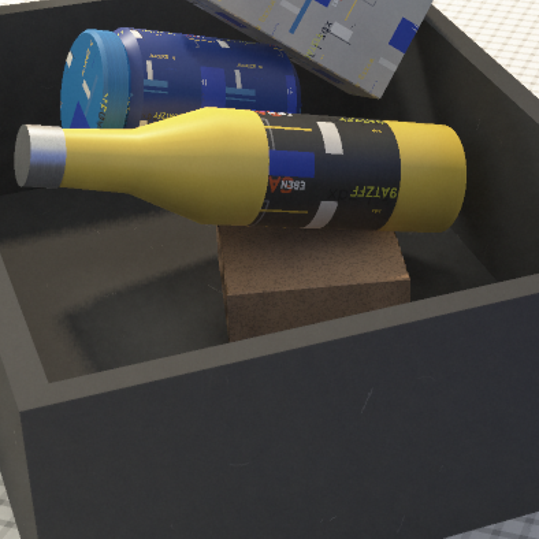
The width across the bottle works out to 0.058 m.
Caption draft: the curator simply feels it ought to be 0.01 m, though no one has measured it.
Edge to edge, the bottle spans 0.058 m.
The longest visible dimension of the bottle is 0.234 m.
